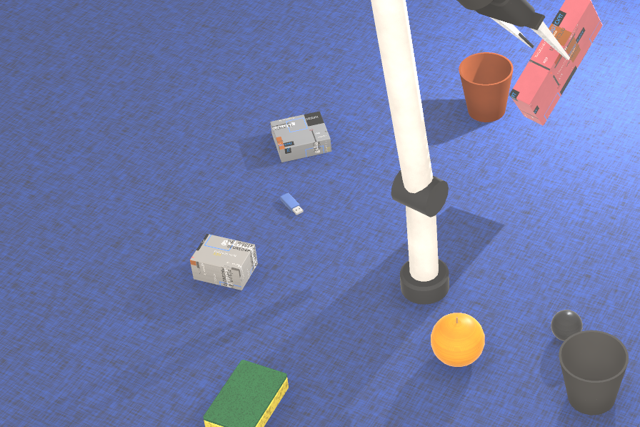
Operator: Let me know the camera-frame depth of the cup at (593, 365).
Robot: Roughly 1.95 m
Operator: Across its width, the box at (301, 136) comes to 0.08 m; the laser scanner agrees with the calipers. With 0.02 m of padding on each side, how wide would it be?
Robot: 0.12 m
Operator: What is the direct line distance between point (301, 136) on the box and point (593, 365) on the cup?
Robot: Roughly 0.61 m
